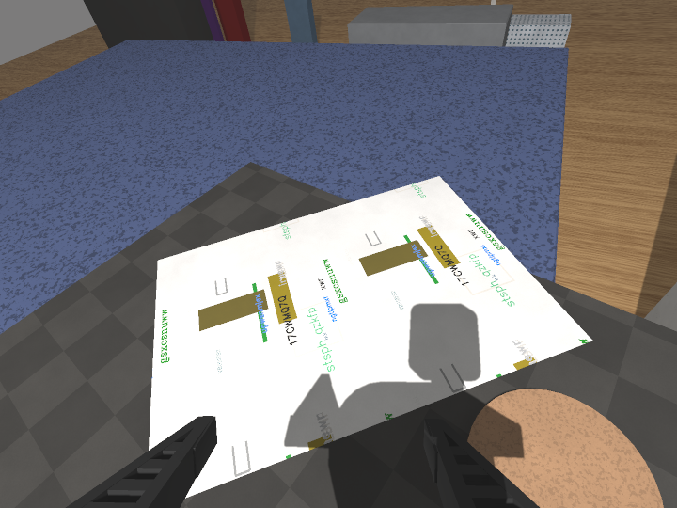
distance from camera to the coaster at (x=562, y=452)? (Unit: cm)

19.8 centimeters

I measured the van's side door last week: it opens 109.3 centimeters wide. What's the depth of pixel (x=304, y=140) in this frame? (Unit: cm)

46.9 centimeters

